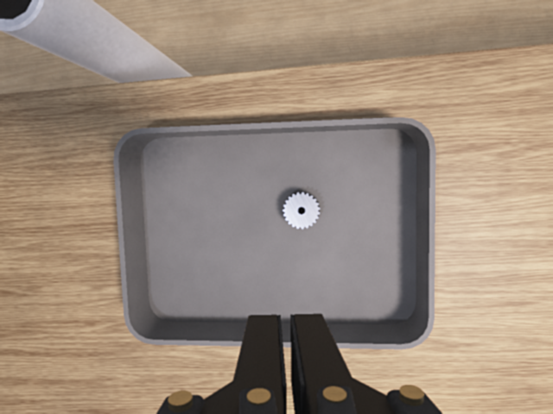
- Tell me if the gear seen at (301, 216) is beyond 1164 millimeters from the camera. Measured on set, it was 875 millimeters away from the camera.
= no
